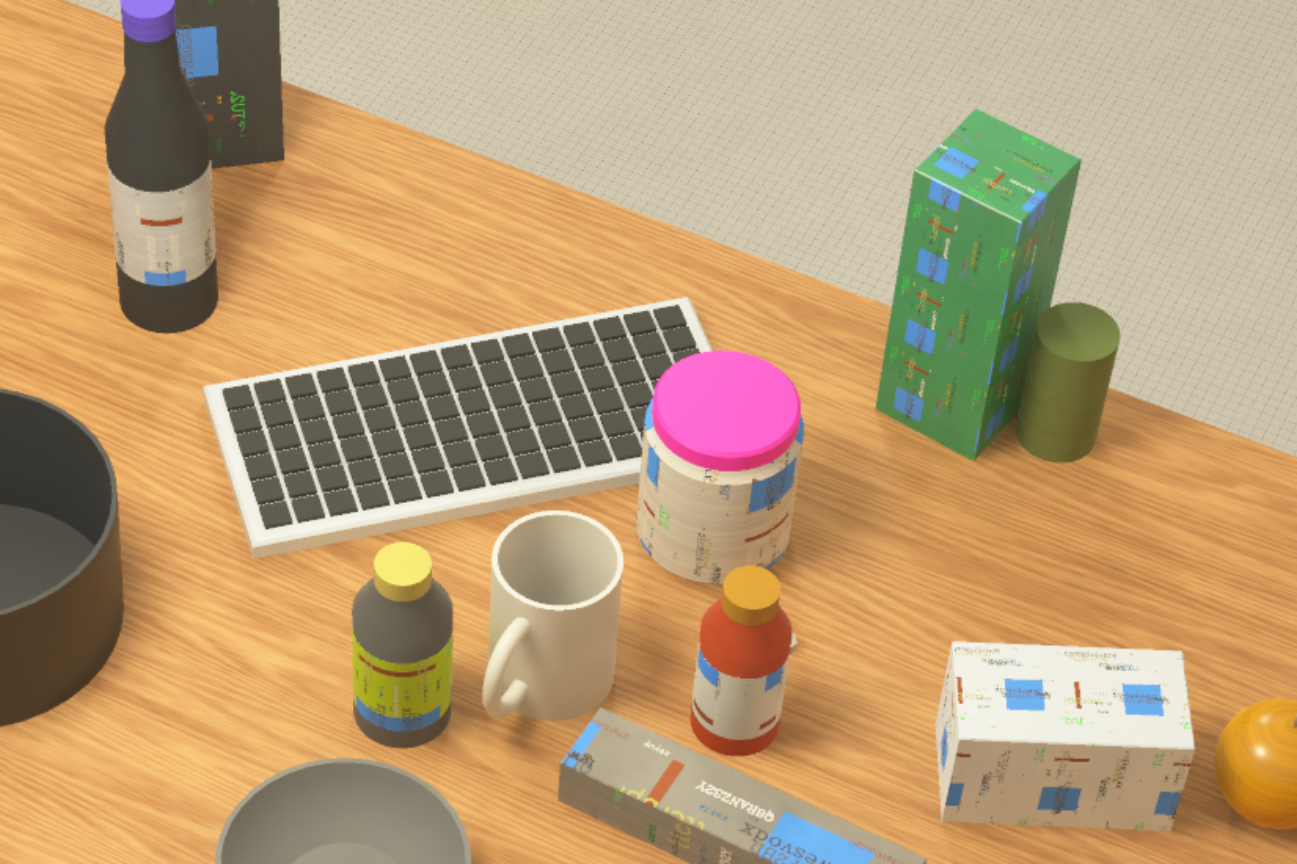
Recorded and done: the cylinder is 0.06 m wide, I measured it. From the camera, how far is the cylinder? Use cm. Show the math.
True size = 6.0 cm (your figure)
Endpoints: (1028, 374), (1106, 390)
Size in pixels = √((1106 − 1028)² + (390 − 374)²) = 80 px
Focal length ≈ 3300 px
Distance from the camera = focal length × true size / size in pixels = 3300 × 6.0 / 80 = 247.5 cm
